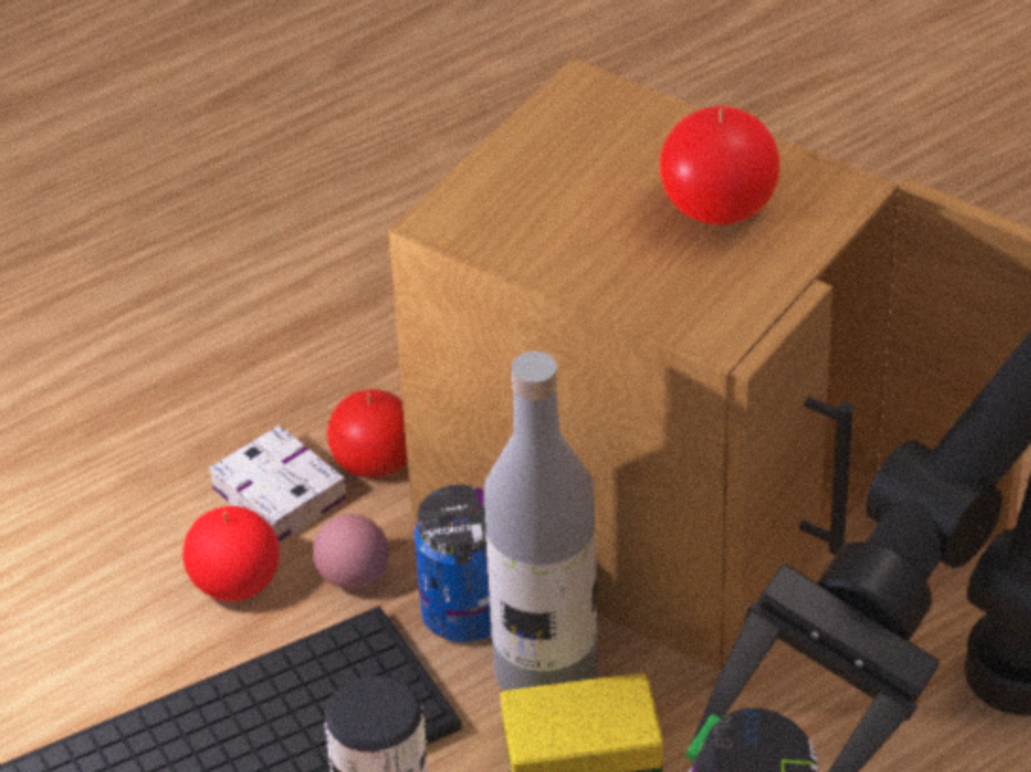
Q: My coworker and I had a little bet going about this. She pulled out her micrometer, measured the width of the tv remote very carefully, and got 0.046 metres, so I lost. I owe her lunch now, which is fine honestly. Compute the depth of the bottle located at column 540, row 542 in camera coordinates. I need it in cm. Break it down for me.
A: Actual span ≈ 7.4 cm
Edge pixels: (485, 522), (593, 516)
Span in the image = √((593 - 485)² + (522 - 516)²) = 108 px
Focal length ≈ 2990 px
Distance = focal length × actual span / span in the image = 2990 × 7.4 / 108 = 204.9 cm
